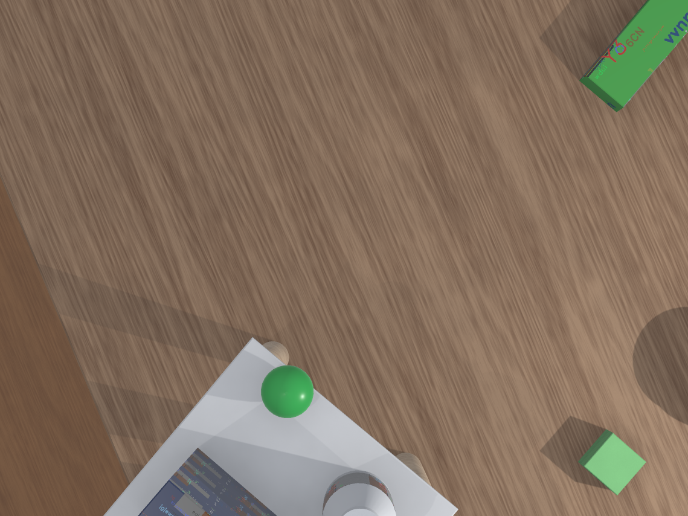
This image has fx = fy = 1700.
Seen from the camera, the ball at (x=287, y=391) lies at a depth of 118.8 centimeters.
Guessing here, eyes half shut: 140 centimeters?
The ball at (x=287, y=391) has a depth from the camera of 118.8 centimeters.
